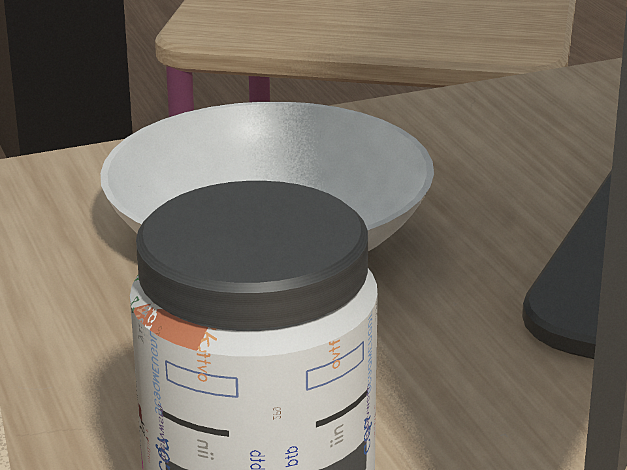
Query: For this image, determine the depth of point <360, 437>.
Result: 45.1 cm.
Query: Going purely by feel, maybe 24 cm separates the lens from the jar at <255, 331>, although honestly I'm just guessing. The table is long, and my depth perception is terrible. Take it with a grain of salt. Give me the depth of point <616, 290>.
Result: 35.4 cm.
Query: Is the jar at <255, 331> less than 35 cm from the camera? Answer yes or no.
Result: No.
